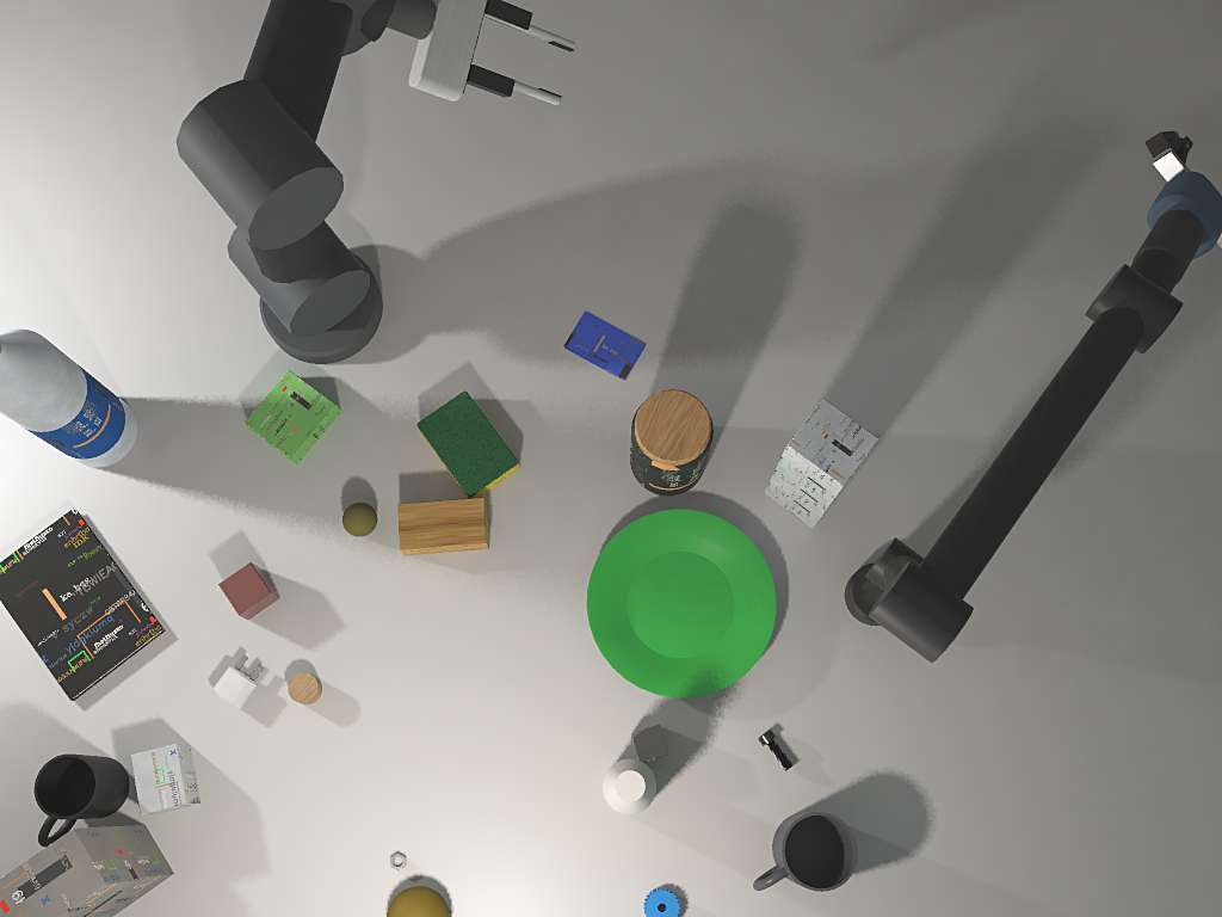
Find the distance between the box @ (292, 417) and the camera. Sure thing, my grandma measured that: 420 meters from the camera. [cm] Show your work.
420 meters can't be right, so I'll go by the picture.
Real size ≈ 7.9 cm
Edge pixels: (267, 396), (318, 437)
Apparent size = √((318 − 267)² + (437 − 396)²) = 65 px
Focal length ≈ 1330 px
Distance = focal length × real size / apparent size = 1330 × 7.9 / 65 = 161.6 cm
